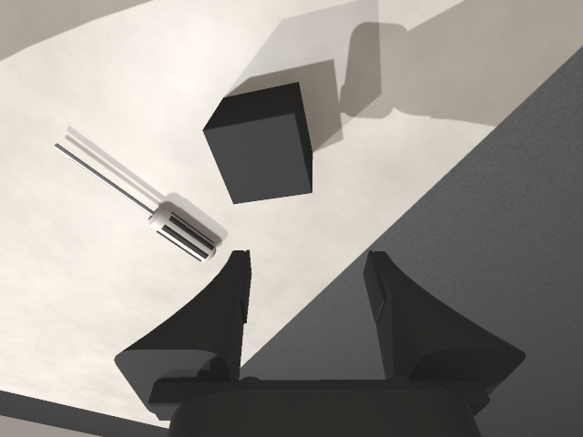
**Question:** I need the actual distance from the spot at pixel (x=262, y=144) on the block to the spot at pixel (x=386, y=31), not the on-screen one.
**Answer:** Approximately 8.5 centimetres.

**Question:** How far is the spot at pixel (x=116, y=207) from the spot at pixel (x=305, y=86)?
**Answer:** Roughly 17.2 centimetres.

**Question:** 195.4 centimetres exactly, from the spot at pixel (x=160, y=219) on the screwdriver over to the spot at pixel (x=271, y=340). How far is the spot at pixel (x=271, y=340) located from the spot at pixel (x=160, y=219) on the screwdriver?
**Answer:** It comes to 195.4 centimetres.

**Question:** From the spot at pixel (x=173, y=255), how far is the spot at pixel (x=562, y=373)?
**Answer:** Straight line: 279 centimetres.

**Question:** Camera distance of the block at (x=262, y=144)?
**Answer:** The camera is 15.8 centimetres from the block at (x=262, y=144).

